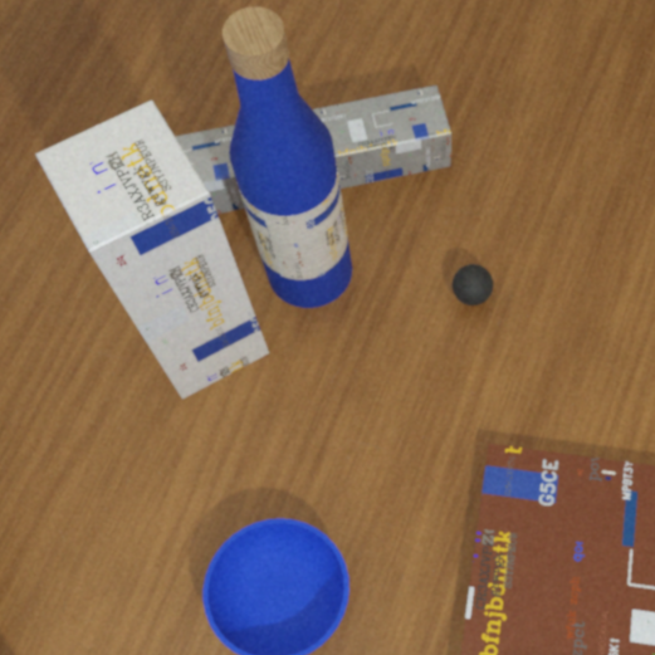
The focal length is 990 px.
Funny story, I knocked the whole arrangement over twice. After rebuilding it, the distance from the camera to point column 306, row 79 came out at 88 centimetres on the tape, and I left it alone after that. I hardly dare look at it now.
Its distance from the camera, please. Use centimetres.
88

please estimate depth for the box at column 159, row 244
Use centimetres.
59.3

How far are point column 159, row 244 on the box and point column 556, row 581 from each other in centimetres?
33.8

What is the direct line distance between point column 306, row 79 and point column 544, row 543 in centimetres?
45.2

